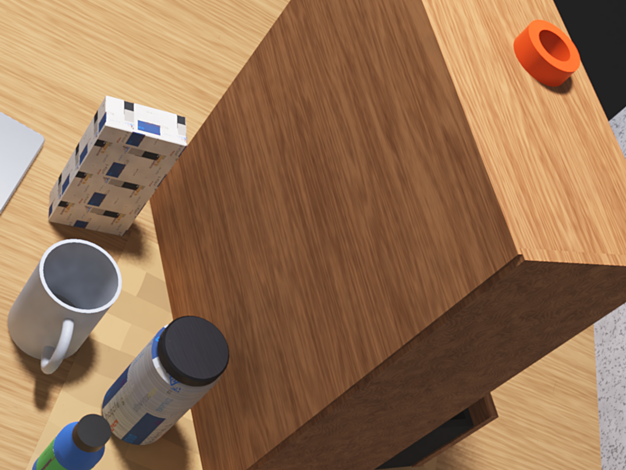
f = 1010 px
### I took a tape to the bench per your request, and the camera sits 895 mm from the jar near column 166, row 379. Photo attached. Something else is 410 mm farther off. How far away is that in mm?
1305 mm.

